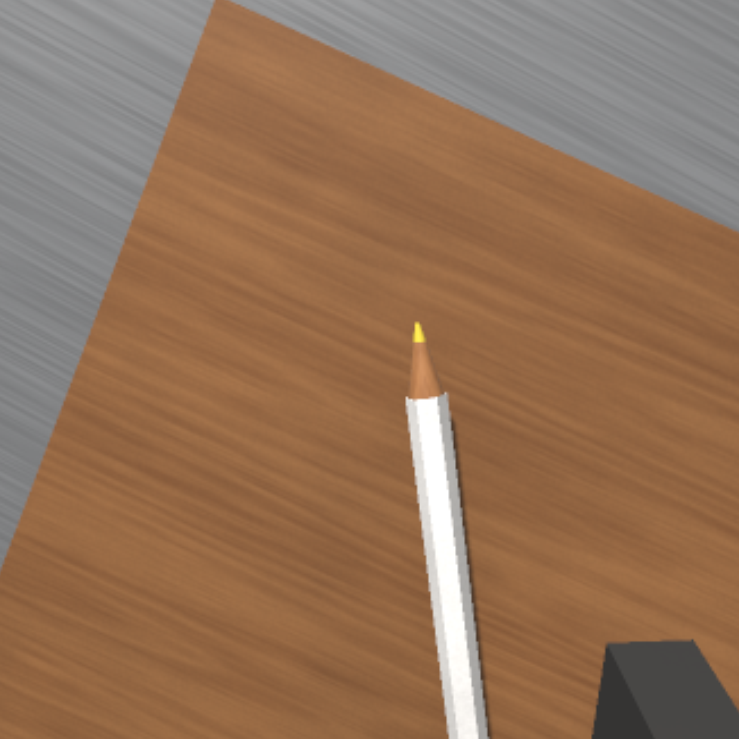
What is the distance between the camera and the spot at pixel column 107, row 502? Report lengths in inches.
7.2 inches
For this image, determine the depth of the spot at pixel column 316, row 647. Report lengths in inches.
7.2 inches
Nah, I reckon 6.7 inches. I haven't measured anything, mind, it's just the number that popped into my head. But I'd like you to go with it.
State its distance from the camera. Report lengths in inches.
7.2 inches
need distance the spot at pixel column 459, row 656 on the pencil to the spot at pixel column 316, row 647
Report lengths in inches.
1.2 inches
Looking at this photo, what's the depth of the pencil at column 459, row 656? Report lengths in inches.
6.9 inches
